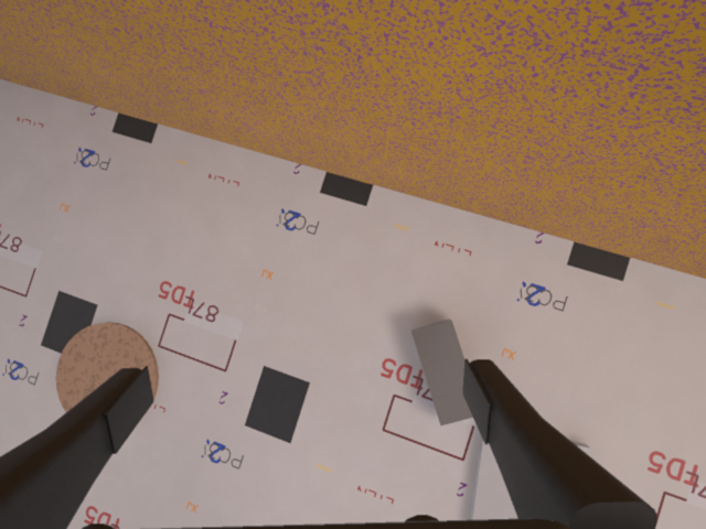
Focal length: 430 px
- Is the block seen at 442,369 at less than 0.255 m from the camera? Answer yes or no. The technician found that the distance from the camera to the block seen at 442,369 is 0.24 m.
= Yes.
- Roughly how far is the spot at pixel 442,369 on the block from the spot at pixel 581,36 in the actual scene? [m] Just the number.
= 0.188
